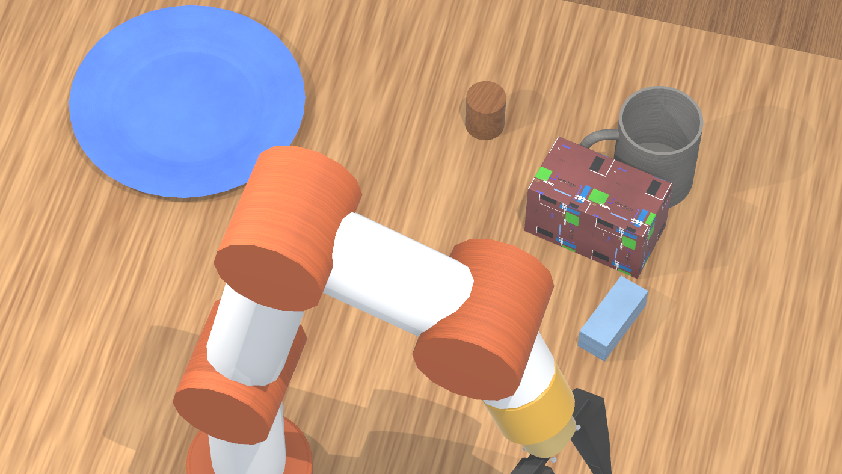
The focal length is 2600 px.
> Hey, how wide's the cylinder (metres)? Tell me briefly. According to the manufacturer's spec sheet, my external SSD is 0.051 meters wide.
It measures about 0.04 meters.
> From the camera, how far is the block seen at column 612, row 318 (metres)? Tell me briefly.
About 2.37 meters from the camera.
